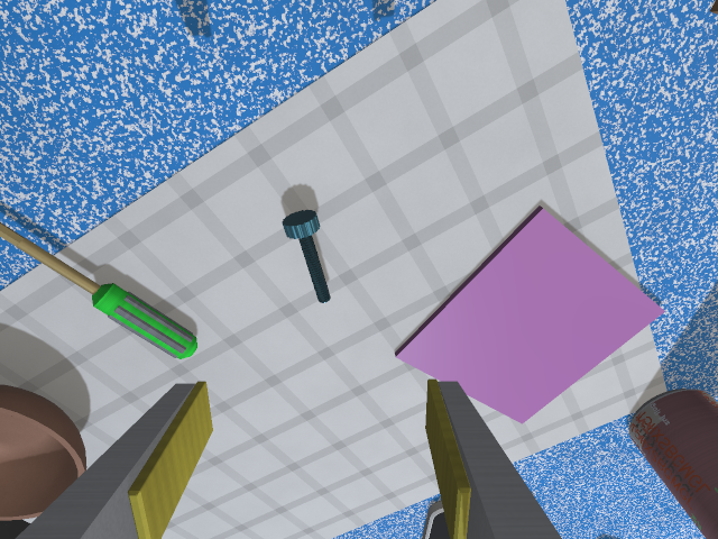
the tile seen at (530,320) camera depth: 8 inches
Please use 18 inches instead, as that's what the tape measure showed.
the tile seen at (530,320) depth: 18 inches
